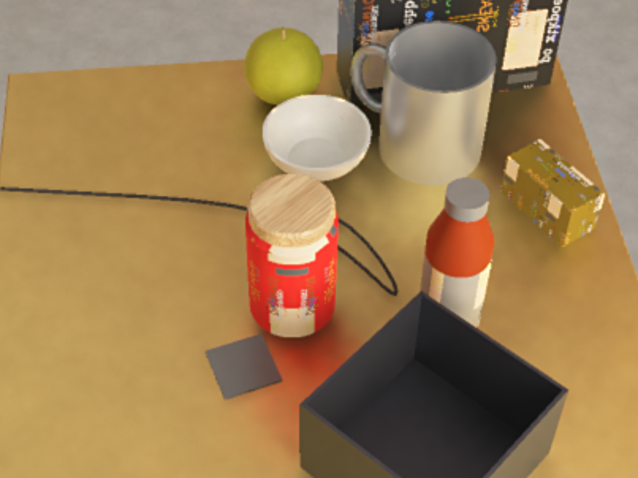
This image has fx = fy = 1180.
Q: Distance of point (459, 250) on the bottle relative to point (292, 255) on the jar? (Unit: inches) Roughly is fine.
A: Point (292, 255) on the jar and point (459, 250) on the bottle are 5 inches apart.
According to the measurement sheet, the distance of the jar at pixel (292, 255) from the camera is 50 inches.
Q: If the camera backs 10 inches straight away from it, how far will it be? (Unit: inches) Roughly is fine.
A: That would be 60 inches.
